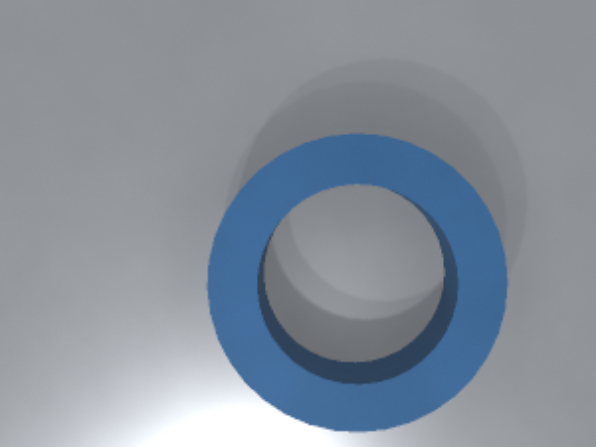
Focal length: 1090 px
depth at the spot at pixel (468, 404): 18 in
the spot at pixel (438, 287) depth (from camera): 17.9 in
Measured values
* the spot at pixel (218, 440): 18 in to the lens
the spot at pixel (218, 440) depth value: 18 in
